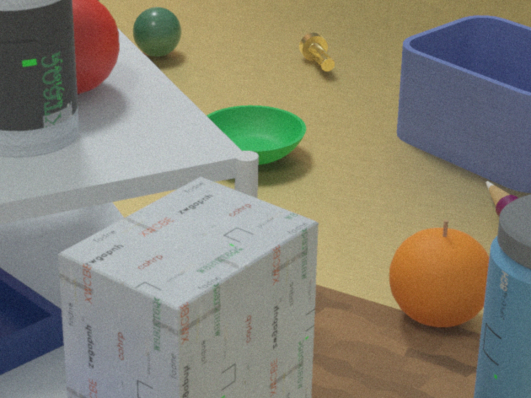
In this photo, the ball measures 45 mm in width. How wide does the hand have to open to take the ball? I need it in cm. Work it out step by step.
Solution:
Physical span ≈ 4.5 cm (as stated)
So the width is 4.5 cm.
